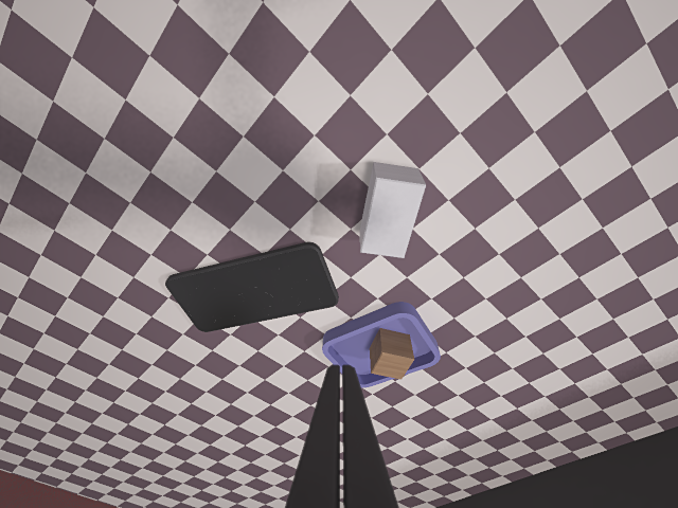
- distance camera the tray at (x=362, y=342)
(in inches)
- Around 14 inches
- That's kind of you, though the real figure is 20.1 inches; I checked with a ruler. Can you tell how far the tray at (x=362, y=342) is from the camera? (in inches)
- 20.1 inches
